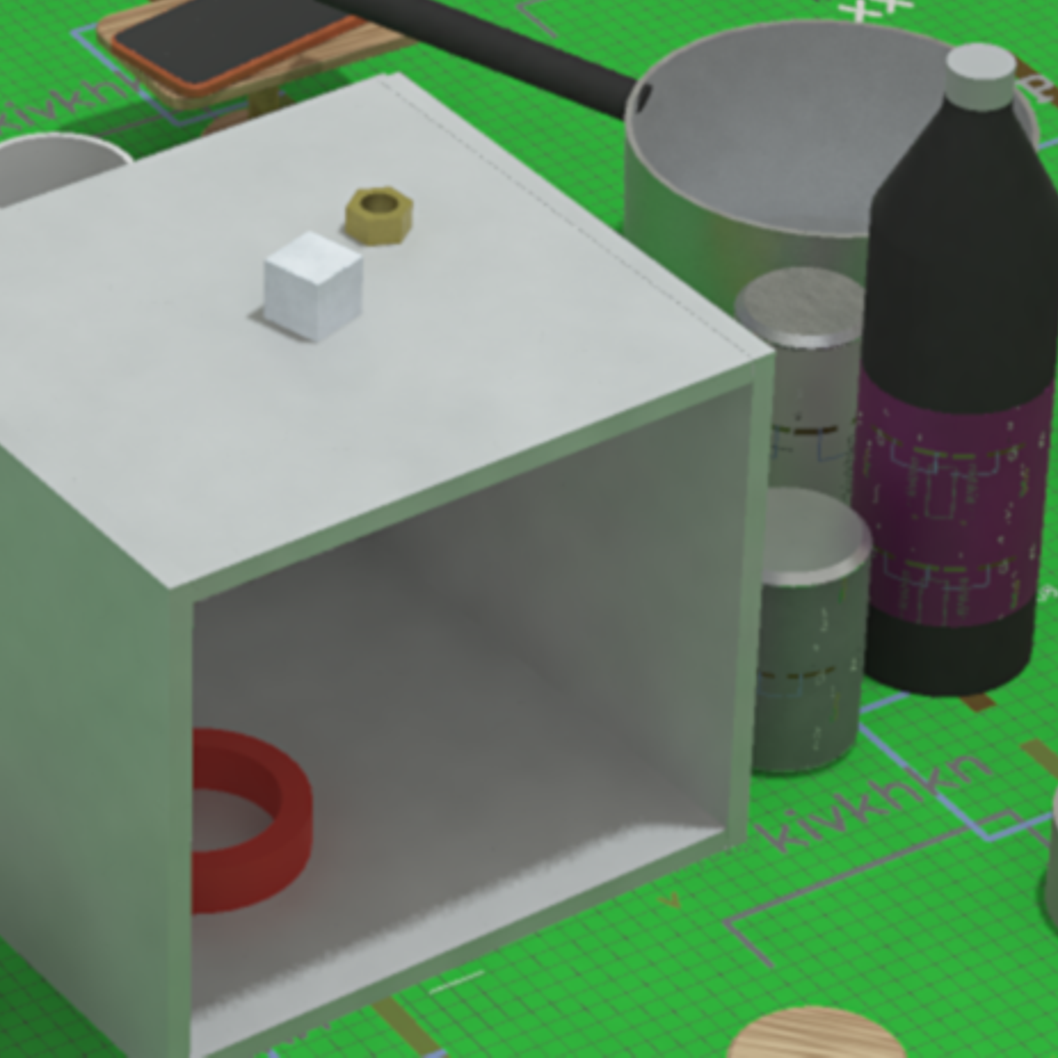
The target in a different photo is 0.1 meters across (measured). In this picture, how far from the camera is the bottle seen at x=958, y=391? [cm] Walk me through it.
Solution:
Actual span: about 8.7 cm
Edges: (859, 364), (1055, 377)
Span in pixels = sqrt((1055 - 859)^2 + (377 - 364)^2) = 196 px
Focal length: about 7020 px
Depth = focal length * actual span / span in pixels = 7020 * 8.7 / 196 = 311.6 cm
